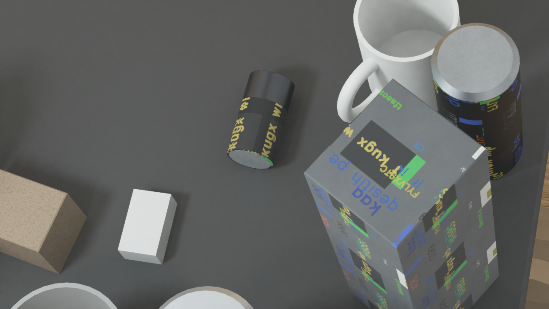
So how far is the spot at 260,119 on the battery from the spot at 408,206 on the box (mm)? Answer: That's roughly 254 mm.
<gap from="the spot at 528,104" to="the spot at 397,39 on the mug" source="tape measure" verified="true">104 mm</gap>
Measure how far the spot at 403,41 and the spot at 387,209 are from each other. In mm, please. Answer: Straight line: 294 mm.
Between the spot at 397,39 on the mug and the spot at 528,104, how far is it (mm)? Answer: It's 104 mm.
